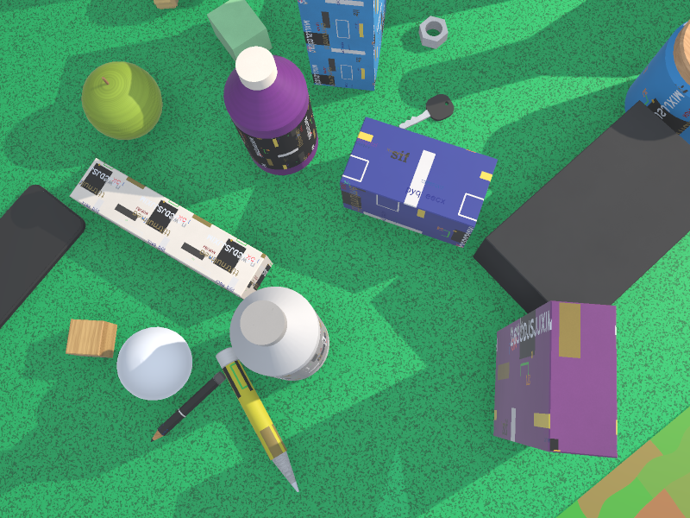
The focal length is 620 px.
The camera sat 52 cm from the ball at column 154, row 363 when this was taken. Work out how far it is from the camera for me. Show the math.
Distance ≈ 52.0 cm (your figure)
Answer: 52.0 cm
